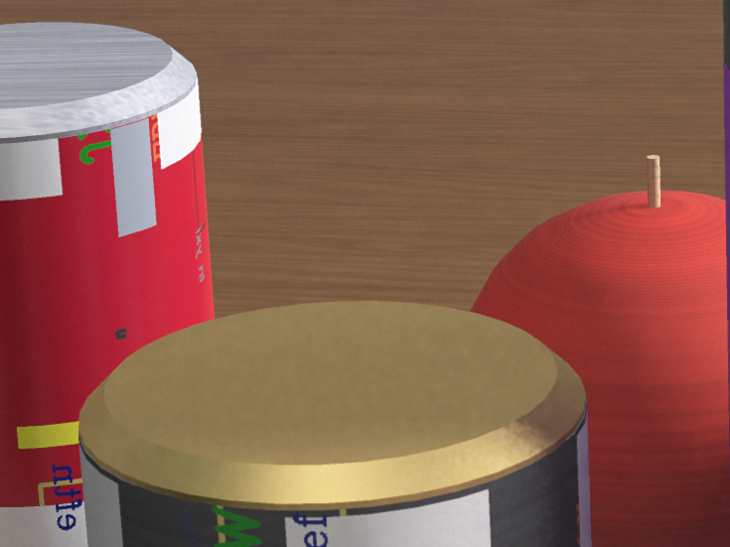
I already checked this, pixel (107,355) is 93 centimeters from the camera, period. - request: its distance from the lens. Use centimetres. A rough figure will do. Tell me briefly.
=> 93 centimeters, going by the figure you gave.
